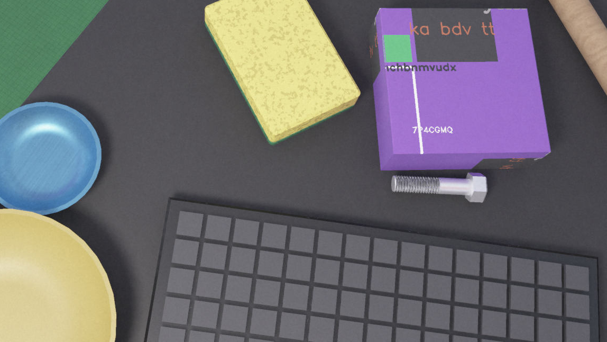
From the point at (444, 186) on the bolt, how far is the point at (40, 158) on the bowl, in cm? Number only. 28.3
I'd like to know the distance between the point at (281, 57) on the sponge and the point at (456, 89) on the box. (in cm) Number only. 12.5
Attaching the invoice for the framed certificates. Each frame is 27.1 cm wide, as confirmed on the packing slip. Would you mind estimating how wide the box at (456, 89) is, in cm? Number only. 11.7
